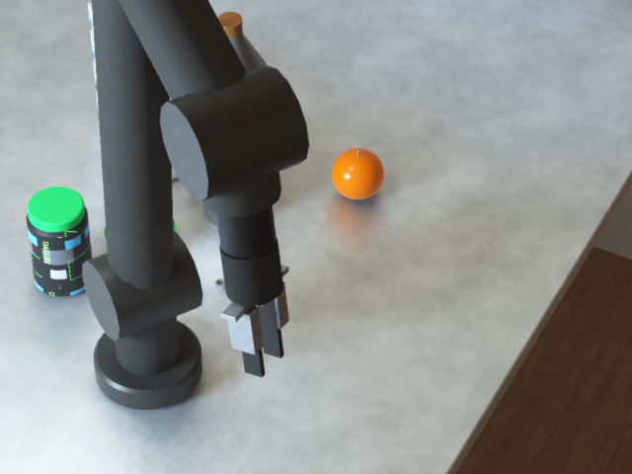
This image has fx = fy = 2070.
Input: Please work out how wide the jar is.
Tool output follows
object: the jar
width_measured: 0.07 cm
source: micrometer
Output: That 0.07 cm doesn't fit this picture. I'd estimate 0.07 meters.
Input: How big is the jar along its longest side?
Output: about 0.14 meters
